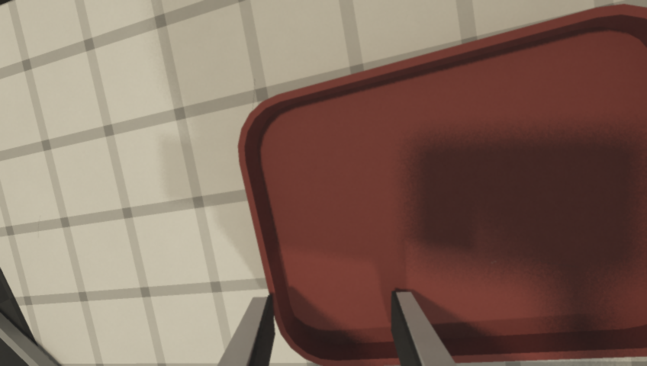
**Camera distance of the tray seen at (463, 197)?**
11.2 centimetres

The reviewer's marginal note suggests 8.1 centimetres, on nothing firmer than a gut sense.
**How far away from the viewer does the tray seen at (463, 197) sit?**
11.2 centimetres

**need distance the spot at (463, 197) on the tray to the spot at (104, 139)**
14.6 centimetres

